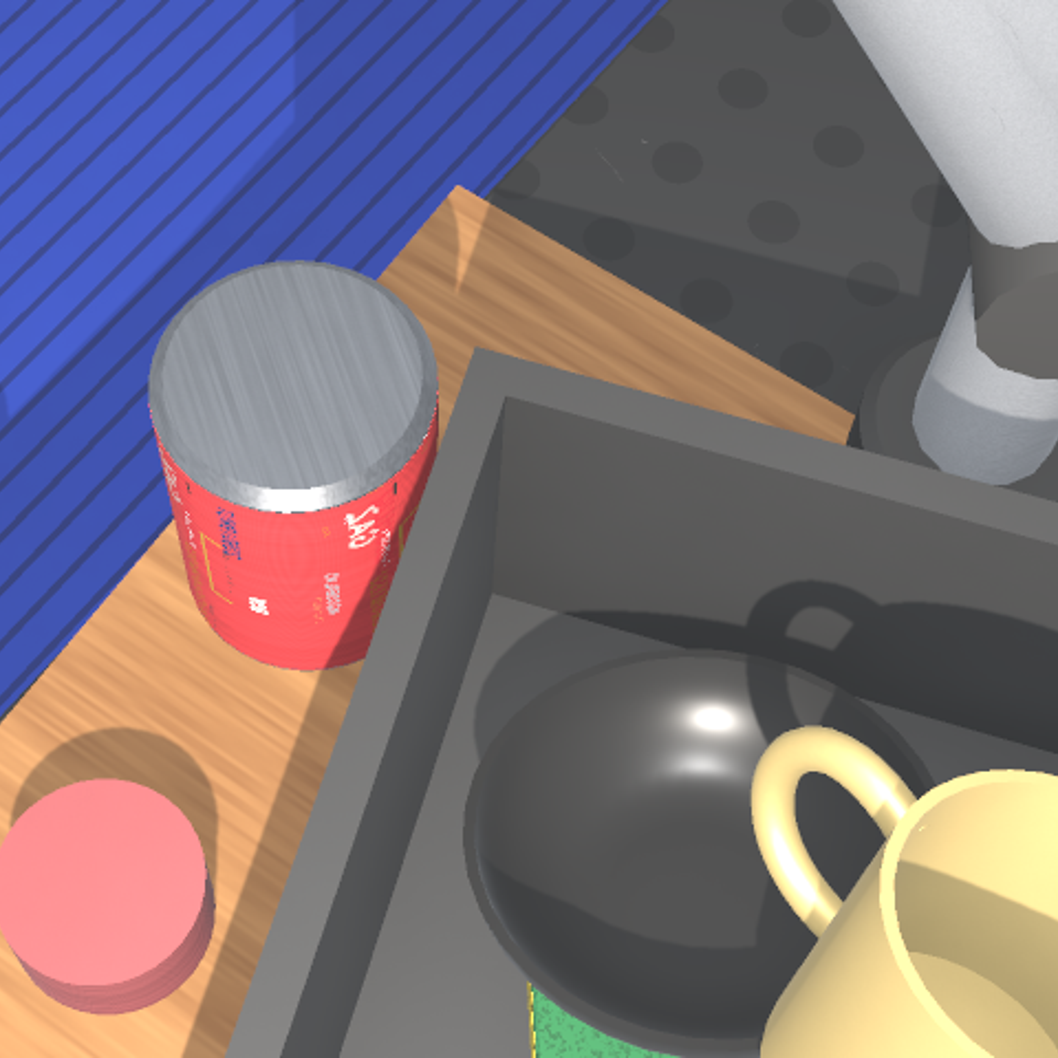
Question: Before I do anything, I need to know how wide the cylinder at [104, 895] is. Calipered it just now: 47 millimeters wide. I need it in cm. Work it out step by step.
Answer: Actual span: about 4.7 cm (from the question)
There's nothing to calculate: the width is 4.7 cm.
